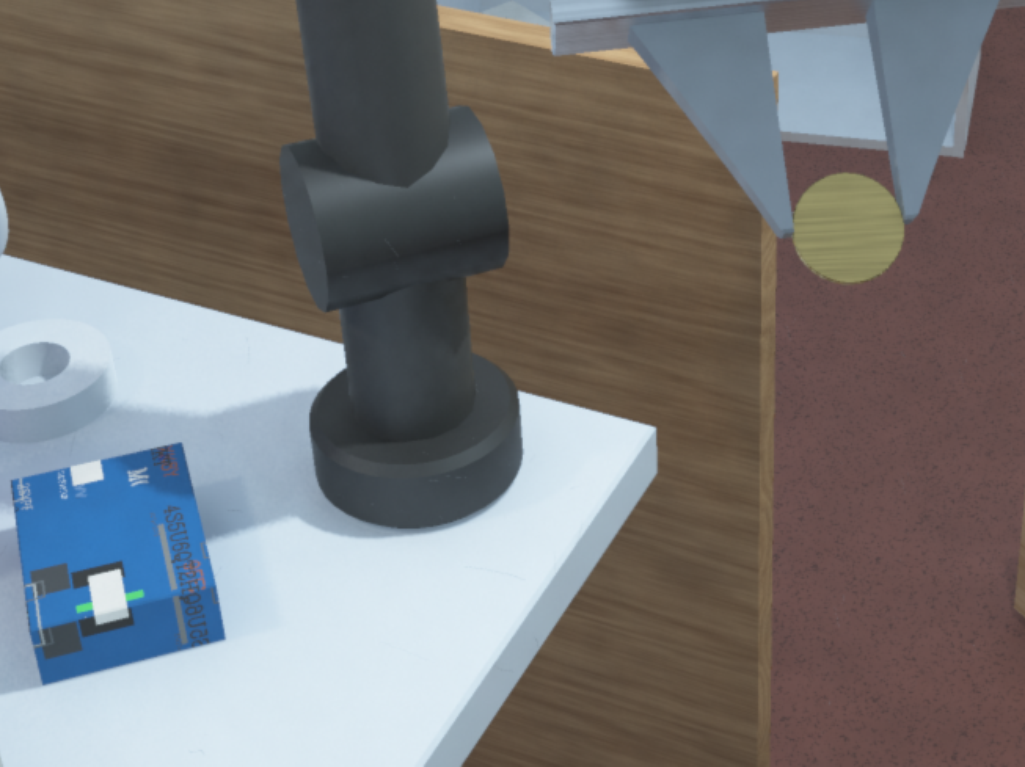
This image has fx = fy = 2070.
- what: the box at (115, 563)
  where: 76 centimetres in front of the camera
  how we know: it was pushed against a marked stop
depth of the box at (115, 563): 76 centimetres
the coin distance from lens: 39 centimetres
